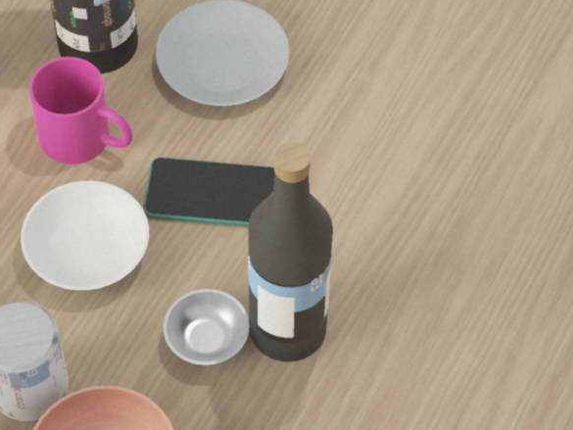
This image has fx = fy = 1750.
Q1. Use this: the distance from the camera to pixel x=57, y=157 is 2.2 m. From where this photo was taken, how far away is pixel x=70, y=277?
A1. 2.11 m.

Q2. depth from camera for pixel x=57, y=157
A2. 2.2 m.

